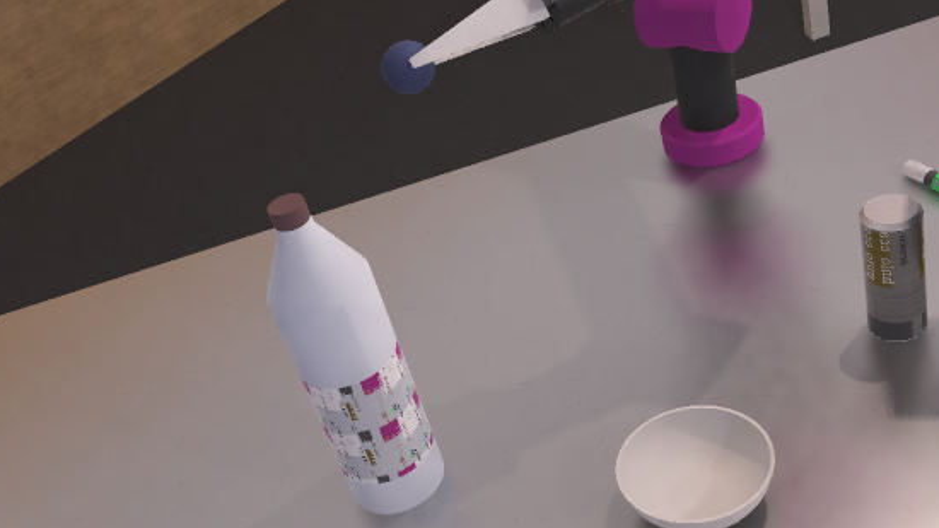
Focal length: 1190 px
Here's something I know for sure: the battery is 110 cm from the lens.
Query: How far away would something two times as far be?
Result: 220 cm
